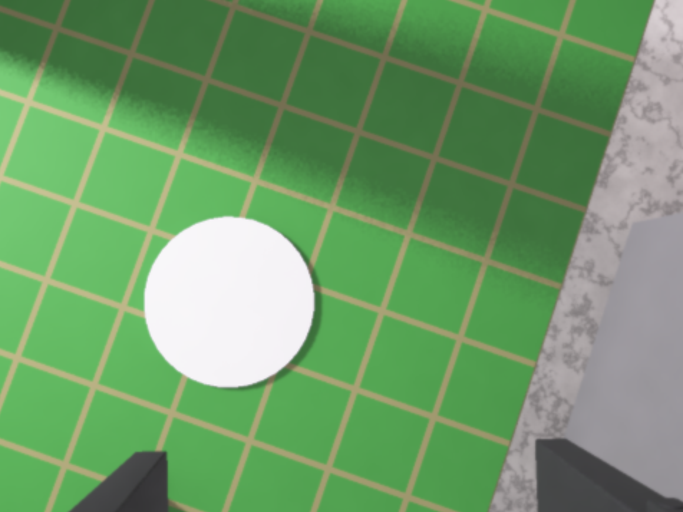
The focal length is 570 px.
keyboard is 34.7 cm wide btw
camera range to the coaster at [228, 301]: 33.6 cm
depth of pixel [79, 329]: 33.6 cm
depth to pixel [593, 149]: 35.4 cm
